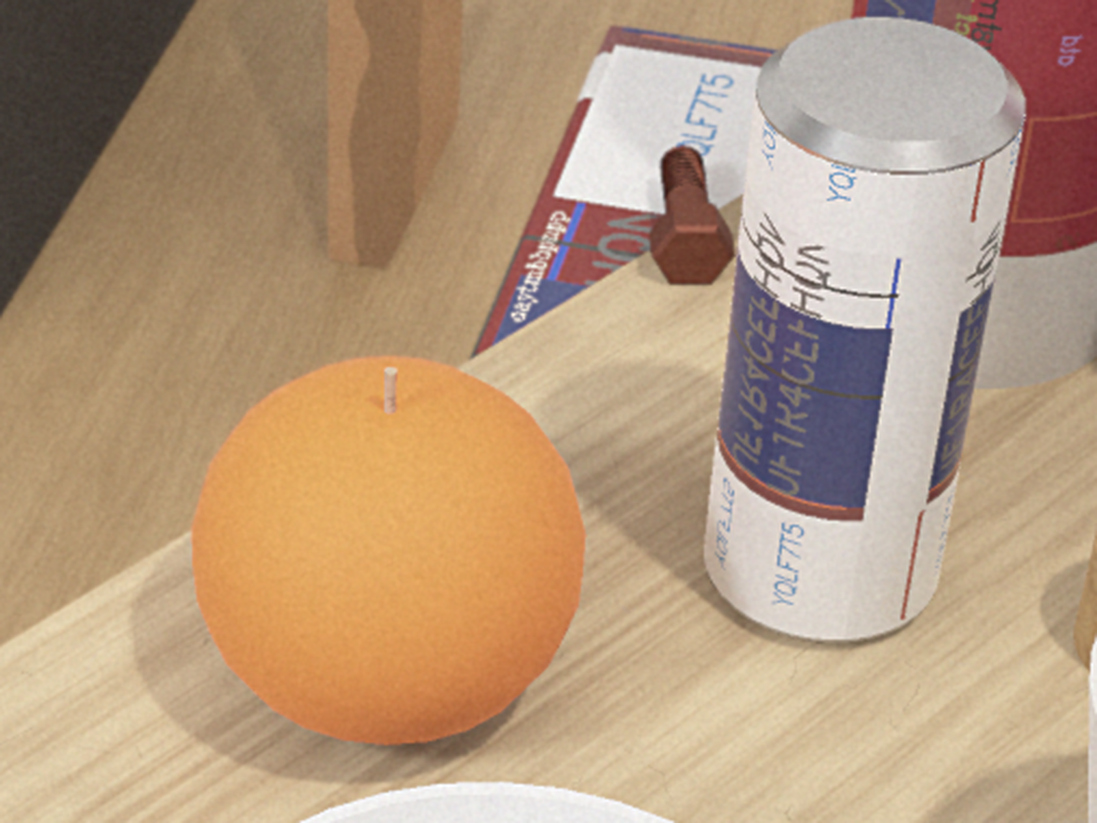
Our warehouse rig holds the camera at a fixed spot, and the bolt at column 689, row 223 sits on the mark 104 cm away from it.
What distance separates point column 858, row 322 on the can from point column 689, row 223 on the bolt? 21.8 cm.
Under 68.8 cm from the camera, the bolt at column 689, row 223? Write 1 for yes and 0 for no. 0
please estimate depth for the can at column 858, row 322 82.9 cm.
